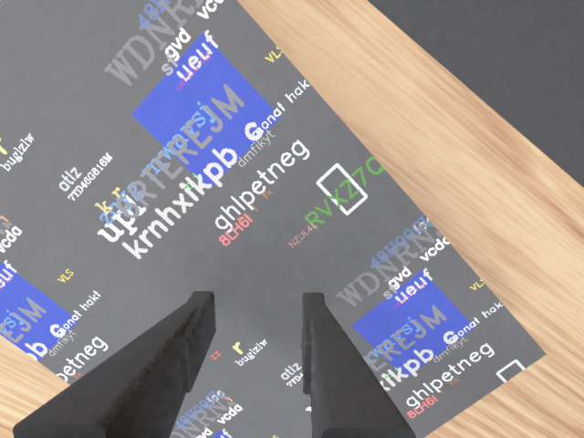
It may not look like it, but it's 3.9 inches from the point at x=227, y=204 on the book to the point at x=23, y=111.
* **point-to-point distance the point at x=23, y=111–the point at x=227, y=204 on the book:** 3.9 inches
